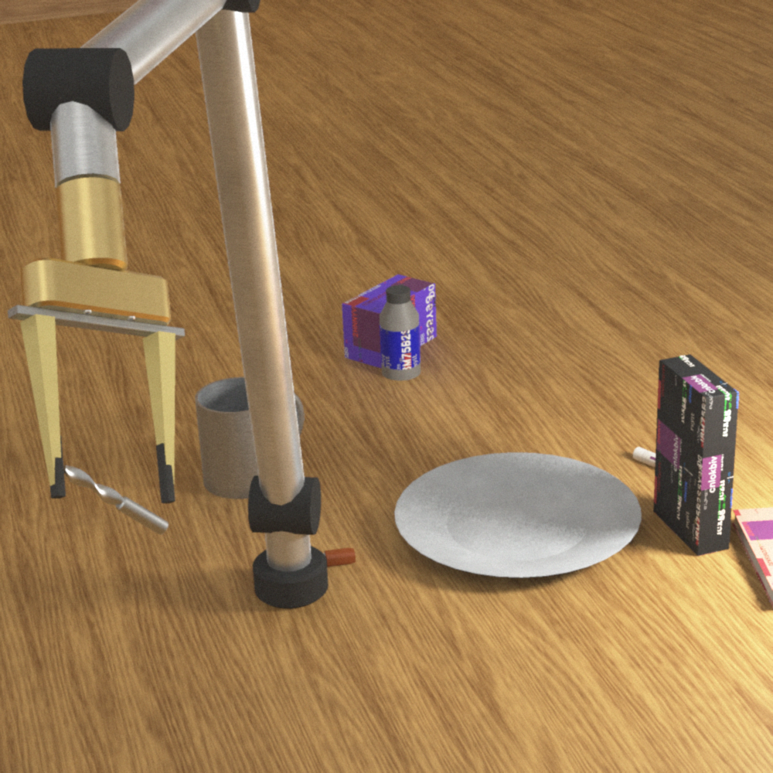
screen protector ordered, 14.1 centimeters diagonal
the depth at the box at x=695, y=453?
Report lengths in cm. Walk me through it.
Physical span ~ 18.9 cm
Edges: (692, 549), (699, 361)
Span in the image = sqrt((699 - 692)**2 + (549 - 361)**2) = 188 px
Focal length ~ 1590 px
Depth = focal length * physical span / span in the image = 1590 * 18.9 / 188 = 159.8 cm
